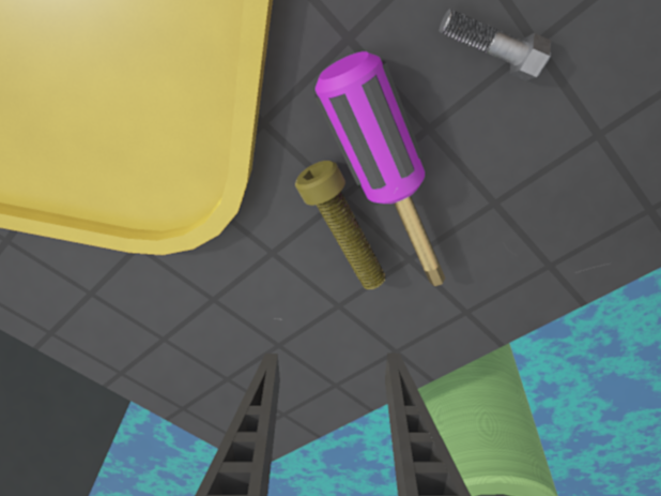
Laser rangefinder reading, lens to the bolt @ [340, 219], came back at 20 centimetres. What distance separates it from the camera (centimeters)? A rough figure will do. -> 20 centimetres
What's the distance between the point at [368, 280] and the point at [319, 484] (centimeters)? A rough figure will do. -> 221 centimetres
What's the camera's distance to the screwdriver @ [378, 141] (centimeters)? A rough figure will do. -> 17 centimetres
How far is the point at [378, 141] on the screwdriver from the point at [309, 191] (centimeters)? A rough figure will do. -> 4 centimetres
